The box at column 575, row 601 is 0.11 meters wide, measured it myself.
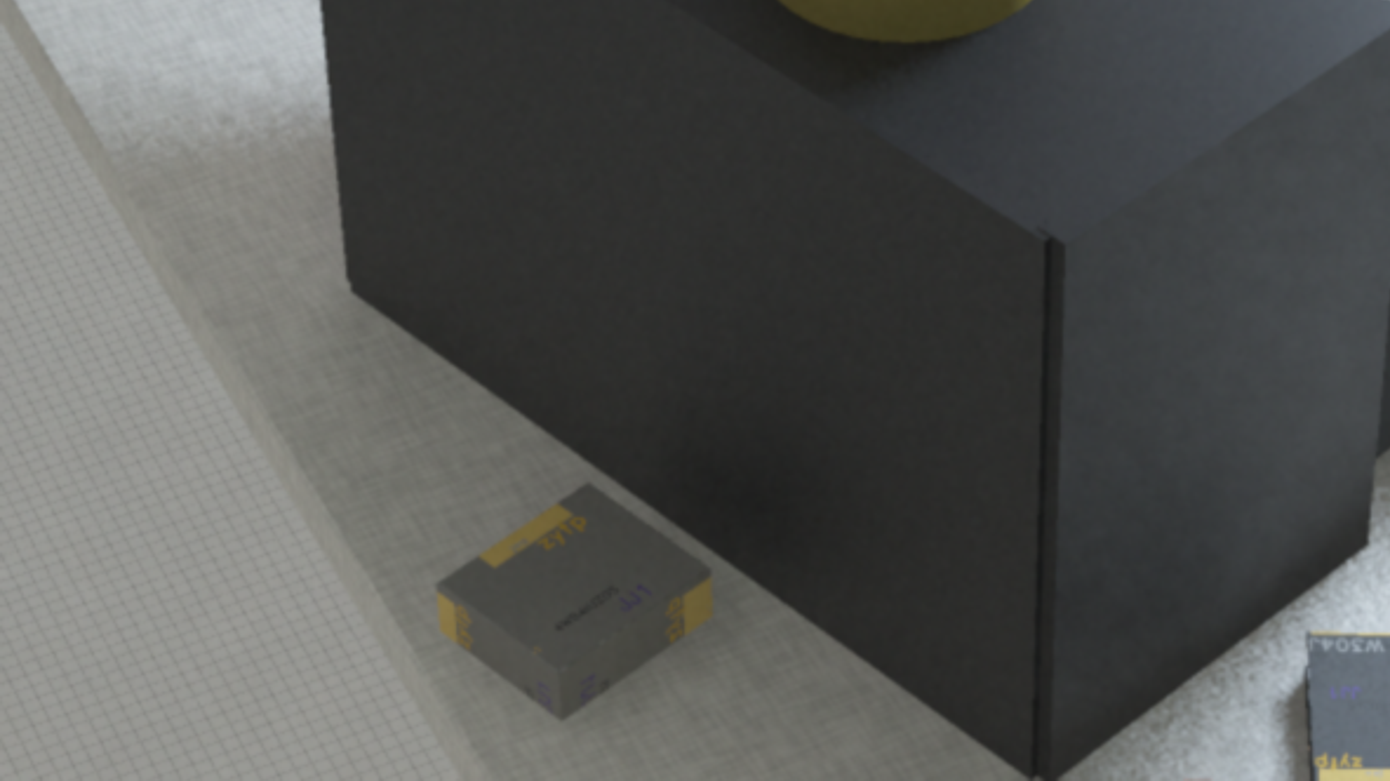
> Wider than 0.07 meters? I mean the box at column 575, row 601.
yep
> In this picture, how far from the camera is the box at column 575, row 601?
2.4 meters
